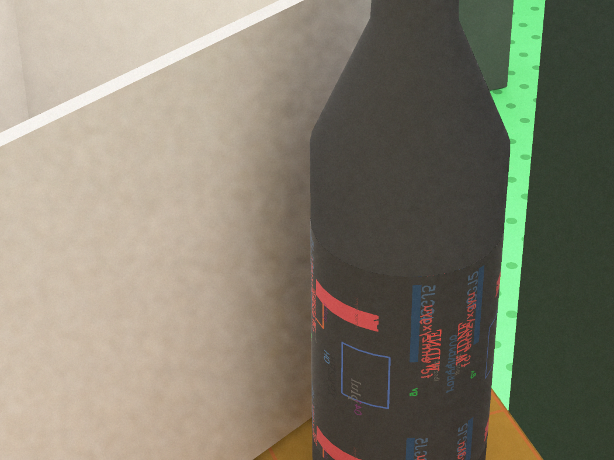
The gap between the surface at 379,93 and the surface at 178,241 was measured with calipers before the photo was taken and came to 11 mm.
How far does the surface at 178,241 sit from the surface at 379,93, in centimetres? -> It looks closer to 10.8 centimeters, so I'd double-check that 11 mm.
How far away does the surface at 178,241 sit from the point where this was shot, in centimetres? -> 60.5 centimeters
